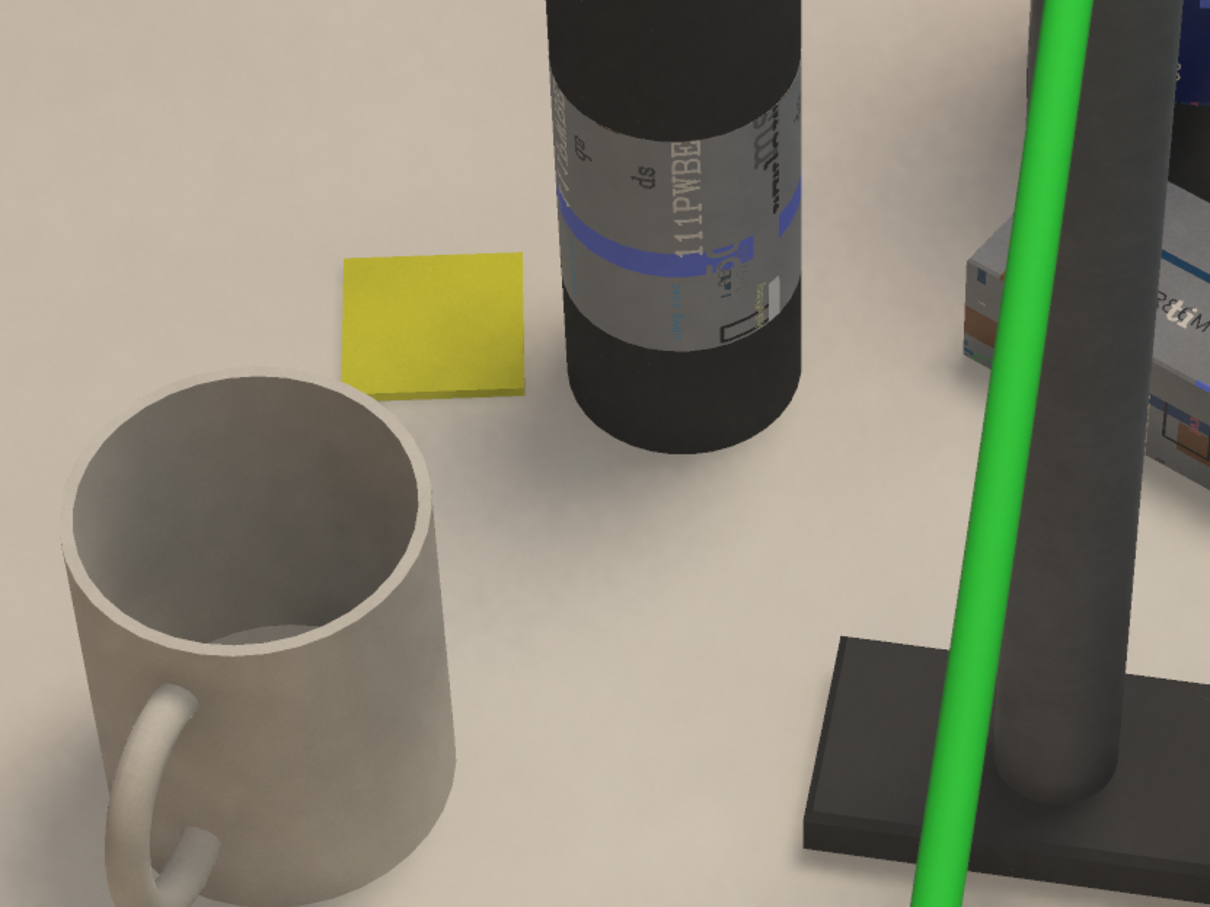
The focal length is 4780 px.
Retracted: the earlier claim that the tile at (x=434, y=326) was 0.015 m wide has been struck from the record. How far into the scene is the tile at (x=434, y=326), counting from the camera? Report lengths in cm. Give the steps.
Actual size ≈ 4.6 cm
Opposite edges: (342, 330), (523, 324)
Apparent size = sqrt((523 - 342)^2 + (330 - 324)^2) = 181 px
Depth = focal length * actual size / apparent size = 4780 * 4.6 / 181 = 121.5 cm
